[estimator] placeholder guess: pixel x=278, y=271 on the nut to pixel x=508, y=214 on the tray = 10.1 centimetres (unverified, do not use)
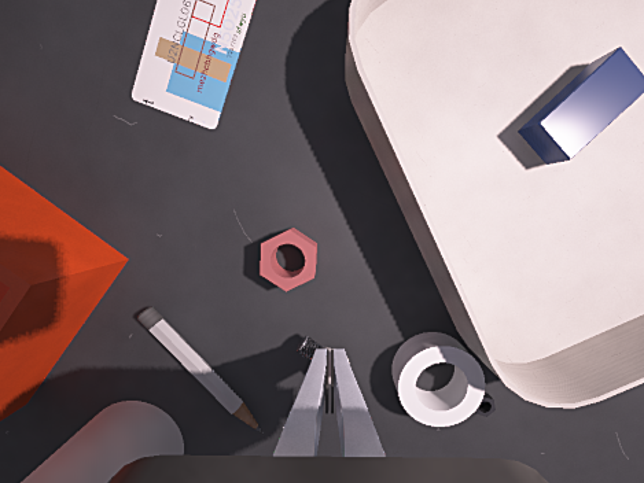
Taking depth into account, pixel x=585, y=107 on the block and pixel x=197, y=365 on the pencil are 27.1 centimetres apart.
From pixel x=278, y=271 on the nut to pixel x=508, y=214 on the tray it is 14.7 centimetres.
